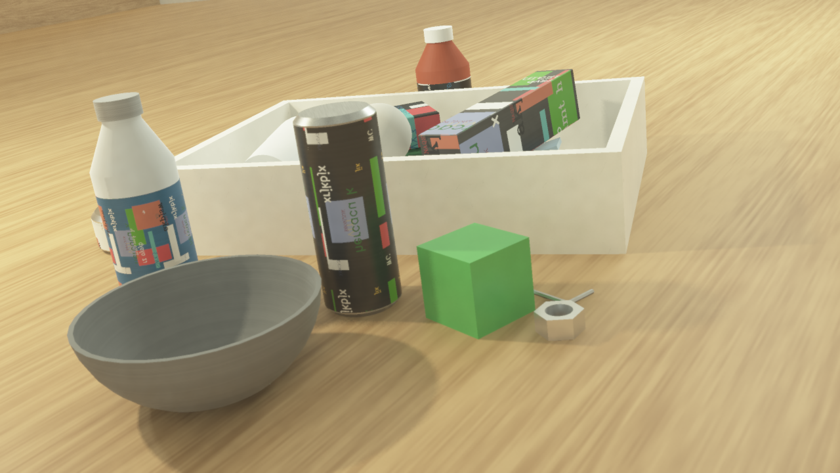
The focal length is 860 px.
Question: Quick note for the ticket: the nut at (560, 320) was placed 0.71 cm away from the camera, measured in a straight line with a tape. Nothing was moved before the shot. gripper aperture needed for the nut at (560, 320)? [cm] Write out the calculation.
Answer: 0.71 cm can't be right, so I'll go by the picture.
Depth ≈ 50.4 cm
Endpoints: (535, 322), (584, 319)
Size in the image = √((584 − 535)² + (322 − 319)²) = 49 px
Physical size = depth × size in the image / focal length = 50.4 × 49 / 860 = 2.9 cm
